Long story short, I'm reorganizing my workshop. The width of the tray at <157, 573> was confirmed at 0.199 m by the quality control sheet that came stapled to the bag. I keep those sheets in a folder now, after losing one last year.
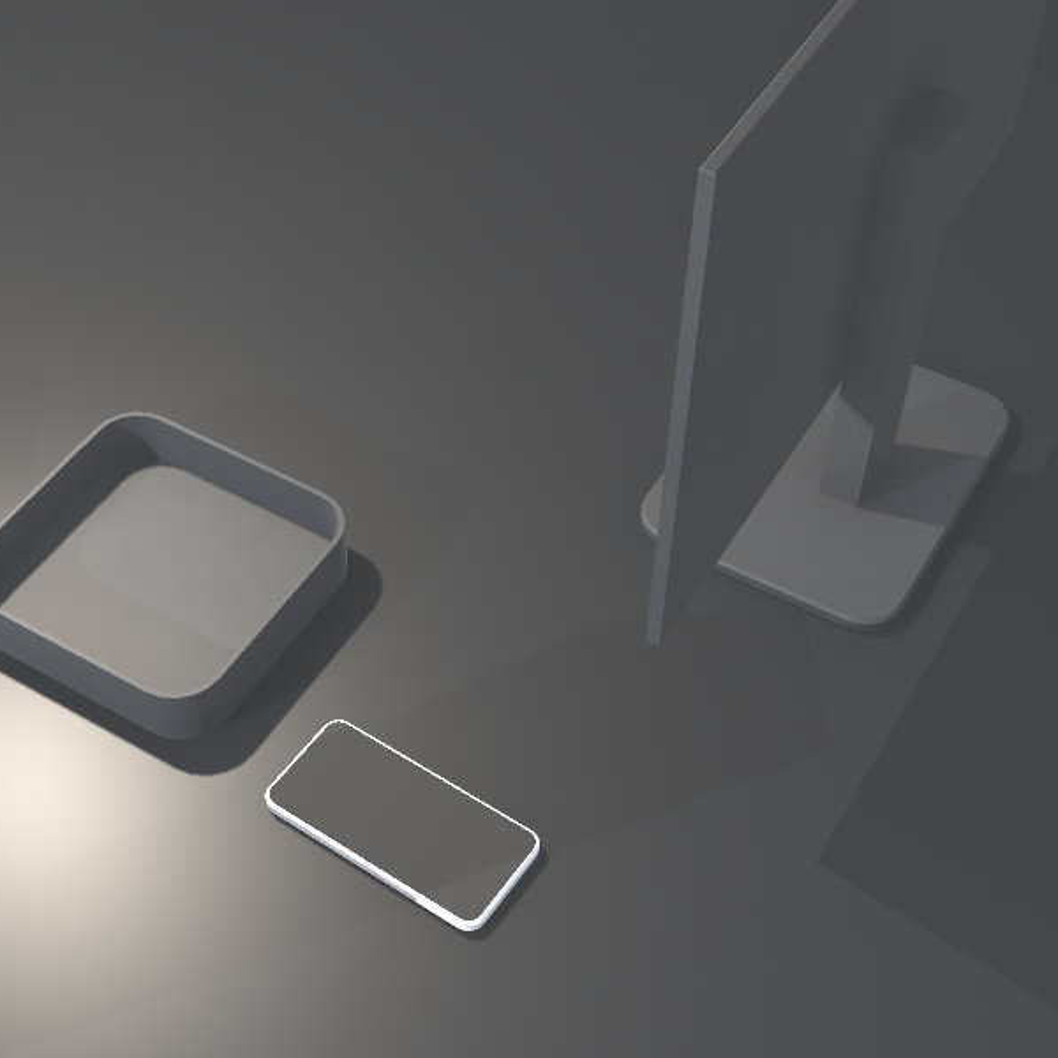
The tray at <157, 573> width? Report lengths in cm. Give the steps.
Actual span = 19.9 cm (your figure)
No estimate is needed, so the answer is 19.9 cm.
